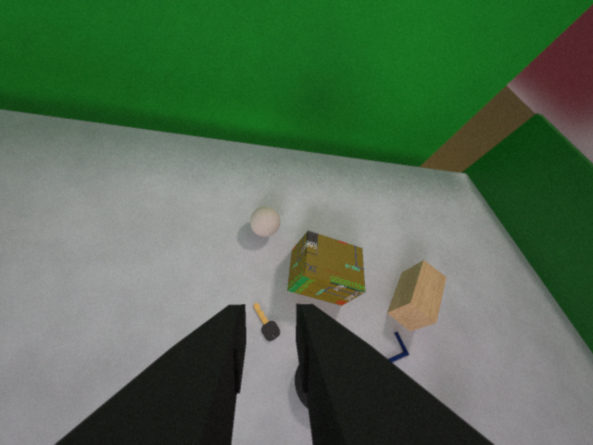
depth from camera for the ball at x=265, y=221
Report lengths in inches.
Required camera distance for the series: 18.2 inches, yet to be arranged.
In camera coordinates, the ball at x=265, y=221 has a depth of 14.3 inches.
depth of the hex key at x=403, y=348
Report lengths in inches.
In camera coordinates, the hex key at x=403, y=348 has a depth of 15.1 inches.
